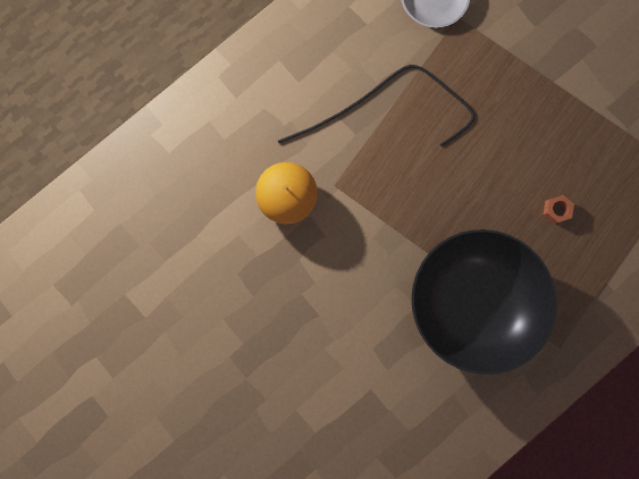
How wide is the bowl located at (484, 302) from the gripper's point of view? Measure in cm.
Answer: 17.7
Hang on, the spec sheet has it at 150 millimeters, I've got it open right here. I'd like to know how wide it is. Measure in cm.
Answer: 15
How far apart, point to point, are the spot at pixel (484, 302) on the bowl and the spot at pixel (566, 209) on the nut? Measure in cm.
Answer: 13.9
